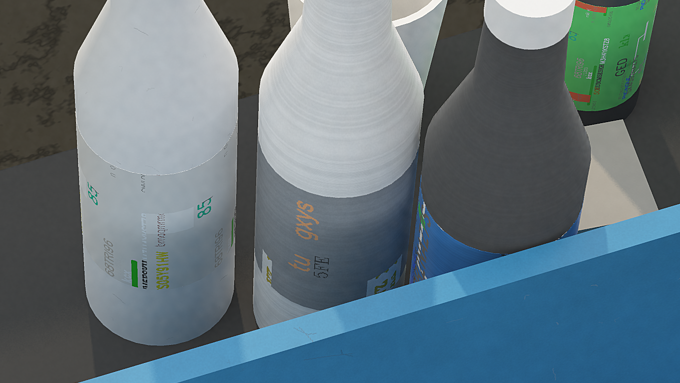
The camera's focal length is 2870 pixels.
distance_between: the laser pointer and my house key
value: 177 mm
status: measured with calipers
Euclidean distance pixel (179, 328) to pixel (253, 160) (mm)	96
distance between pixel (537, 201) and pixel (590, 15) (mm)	158
